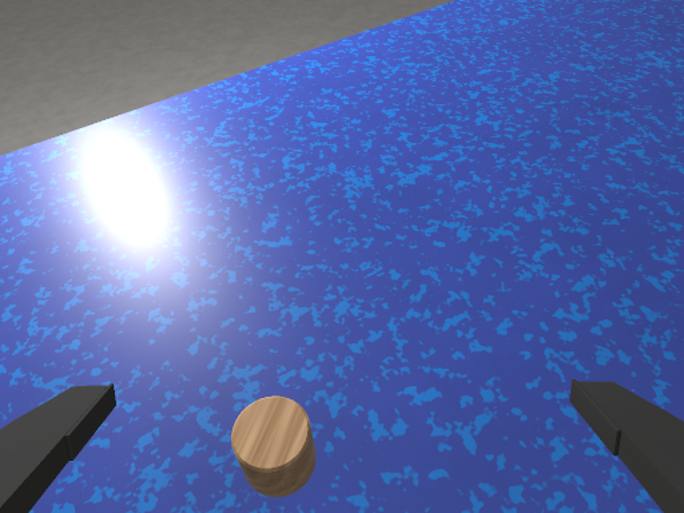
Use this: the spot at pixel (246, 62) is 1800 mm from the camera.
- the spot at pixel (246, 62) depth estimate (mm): 1800
